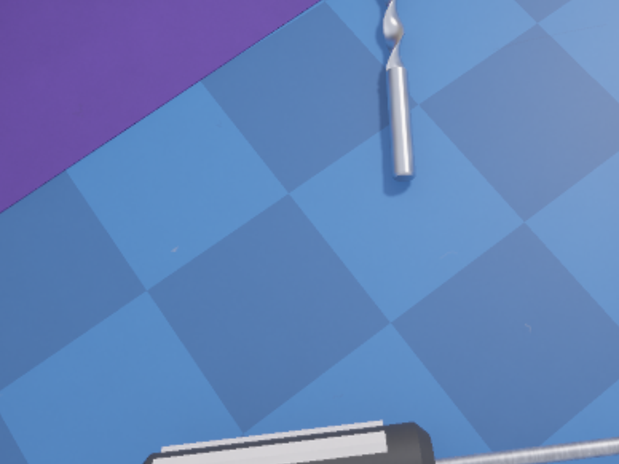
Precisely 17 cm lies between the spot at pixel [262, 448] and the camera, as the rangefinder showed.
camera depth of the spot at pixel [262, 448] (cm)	17
